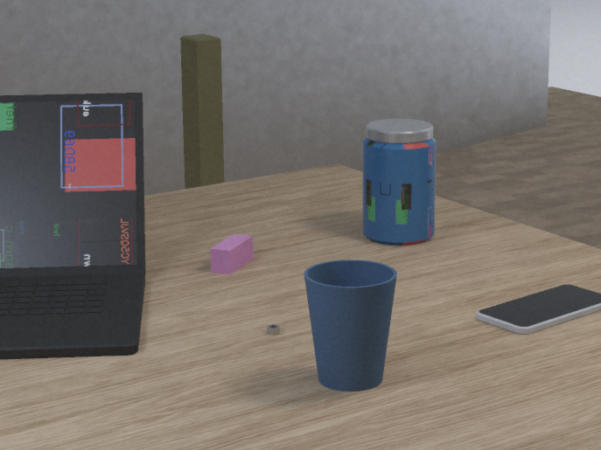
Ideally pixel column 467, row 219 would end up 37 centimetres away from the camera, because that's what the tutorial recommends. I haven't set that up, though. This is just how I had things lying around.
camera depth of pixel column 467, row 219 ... 189 centimetres
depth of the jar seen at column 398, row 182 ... 176 centimetres
